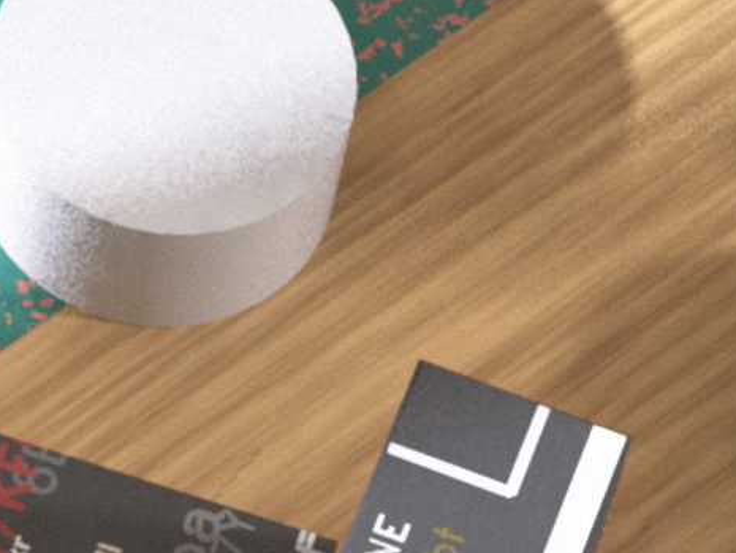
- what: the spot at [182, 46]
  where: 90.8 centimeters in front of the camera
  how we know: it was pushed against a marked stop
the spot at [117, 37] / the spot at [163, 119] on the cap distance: 1.2 centimeters.
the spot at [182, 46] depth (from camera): 90.8 centimeters.
